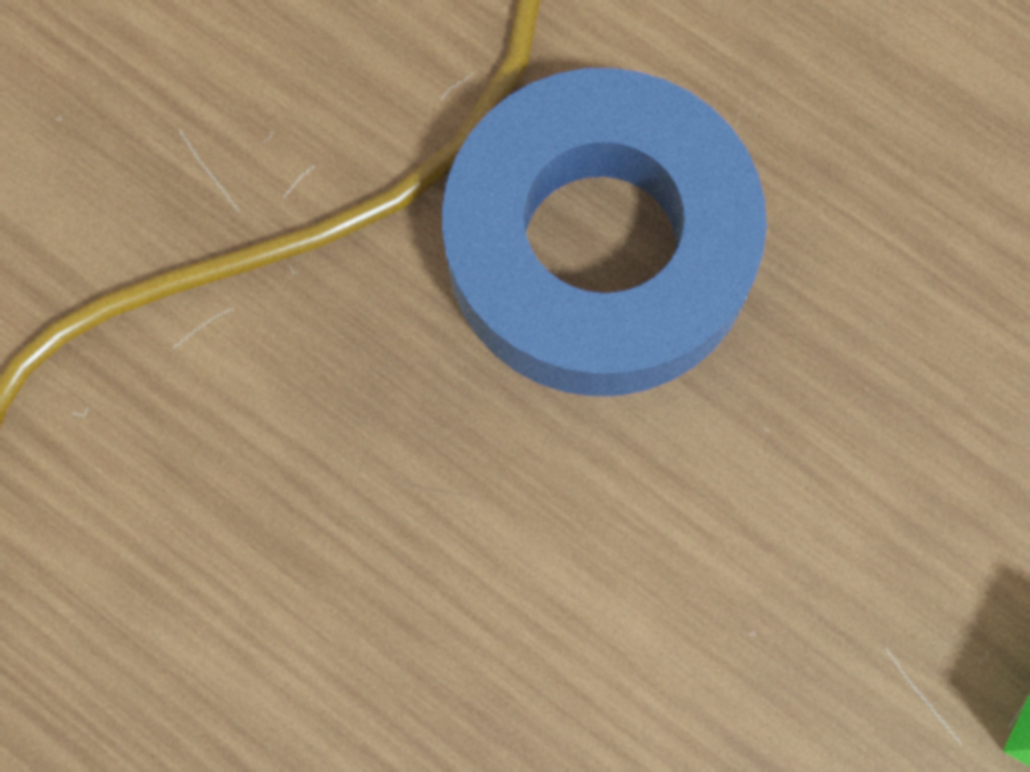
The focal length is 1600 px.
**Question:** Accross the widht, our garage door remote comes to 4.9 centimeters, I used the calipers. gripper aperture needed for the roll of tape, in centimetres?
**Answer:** Something like 6.4 centimeters.

